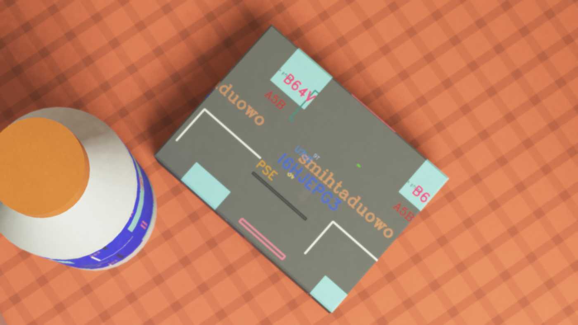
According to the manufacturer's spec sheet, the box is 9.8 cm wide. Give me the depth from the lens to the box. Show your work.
True size = 9.8 cm, as given
Edge pixels: (212, 90), (389, 246)
Apparent size = sqrt((389 - 212)^2 + (246 - 90)^2) = 236 px
Focal length ≈ 1450 px
Distance from the camera = focal length * true size / apparent size = 1450 * 9.8 / 236 = 60.2 cm
